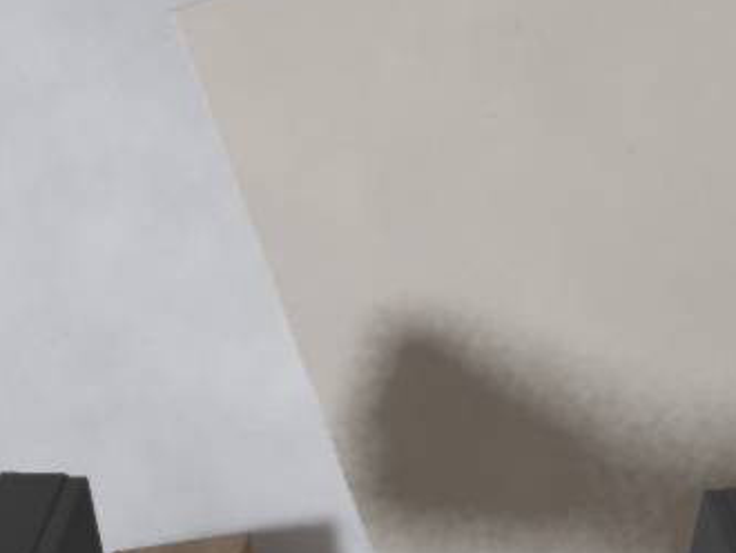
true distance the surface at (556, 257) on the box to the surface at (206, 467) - 12.7 centimetres
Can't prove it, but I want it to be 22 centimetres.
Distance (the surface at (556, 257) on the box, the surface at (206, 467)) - 12.7 centimetres
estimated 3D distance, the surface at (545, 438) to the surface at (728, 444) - 3.6 centimetres
